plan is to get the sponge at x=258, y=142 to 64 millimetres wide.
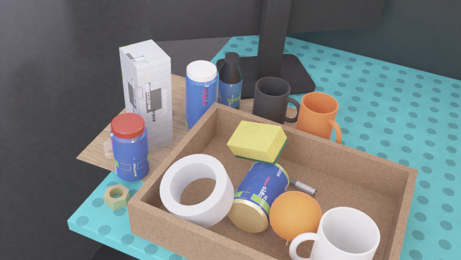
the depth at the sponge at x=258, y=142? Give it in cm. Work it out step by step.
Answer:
Physical size ≈ 6.7 cm
Endpoints: (253, 160), (261, 123)
Size in the image = √((261 - 253)² + (160 - 123)²) = 38 px
Focal length ≈ 460 px
Distance from the camera = focal length · physical size / size in the image = 460 · 6.7 / 38 = 81.1 cm
